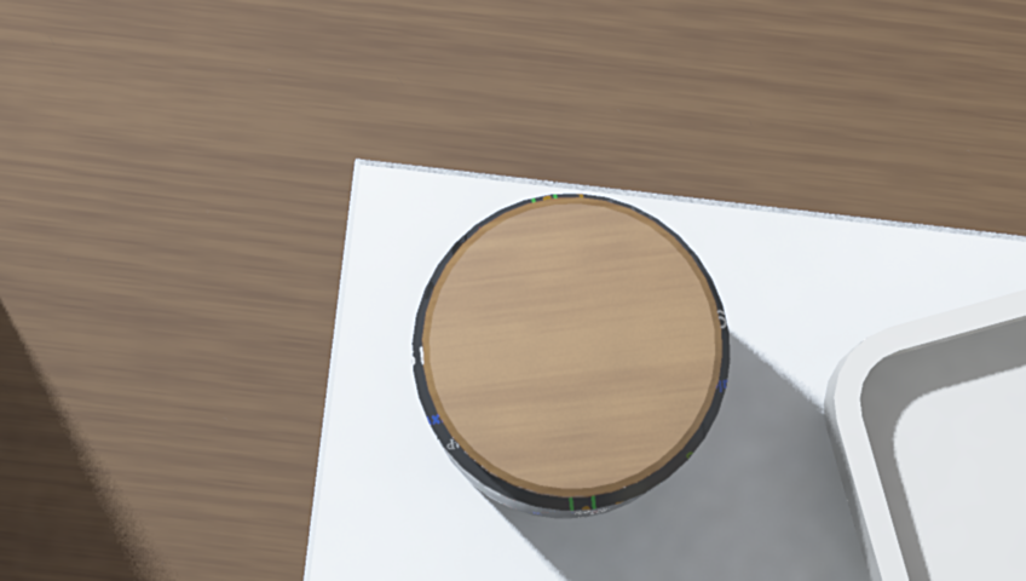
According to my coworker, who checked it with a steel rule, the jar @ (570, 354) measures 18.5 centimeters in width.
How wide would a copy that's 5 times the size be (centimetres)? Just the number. 92.5
